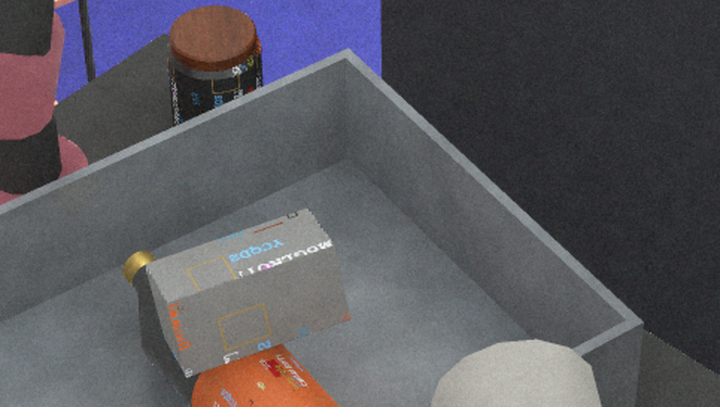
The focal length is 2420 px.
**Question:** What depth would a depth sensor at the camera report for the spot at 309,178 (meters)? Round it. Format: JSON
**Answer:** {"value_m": 2.1}

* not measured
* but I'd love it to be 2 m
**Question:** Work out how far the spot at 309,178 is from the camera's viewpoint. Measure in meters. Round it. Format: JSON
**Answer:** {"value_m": 2.1}

